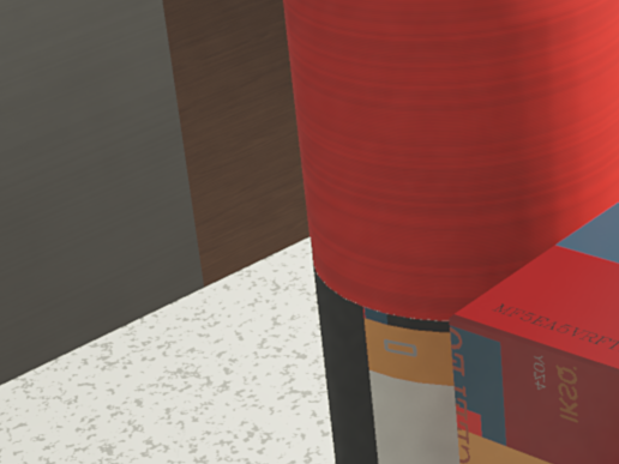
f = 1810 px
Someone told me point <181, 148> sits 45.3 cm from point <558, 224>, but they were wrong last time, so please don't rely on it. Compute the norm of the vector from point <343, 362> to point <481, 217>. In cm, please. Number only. 6.6
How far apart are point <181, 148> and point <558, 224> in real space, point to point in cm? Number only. 57.2
